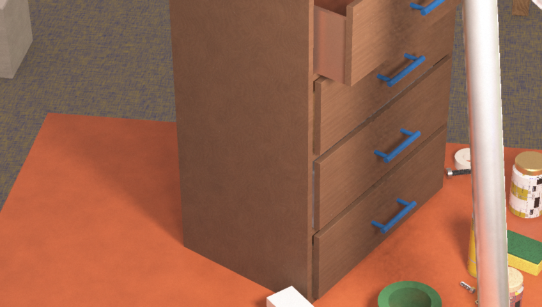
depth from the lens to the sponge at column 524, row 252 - 2.65 m
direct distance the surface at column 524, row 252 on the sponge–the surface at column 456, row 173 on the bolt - 0.29 m
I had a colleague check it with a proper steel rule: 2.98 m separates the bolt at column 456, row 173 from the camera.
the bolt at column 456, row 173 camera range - 2.98 m
